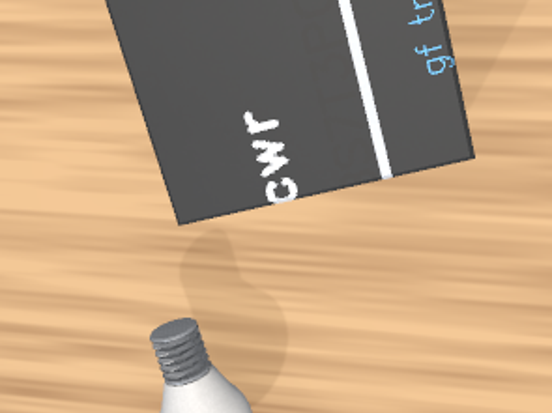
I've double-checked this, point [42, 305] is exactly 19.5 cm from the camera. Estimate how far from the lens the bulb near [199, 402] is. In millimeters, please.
175
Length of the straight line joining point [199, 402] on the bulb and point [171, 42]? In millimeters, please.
80
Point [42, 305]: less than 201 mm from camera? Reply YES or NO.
YES
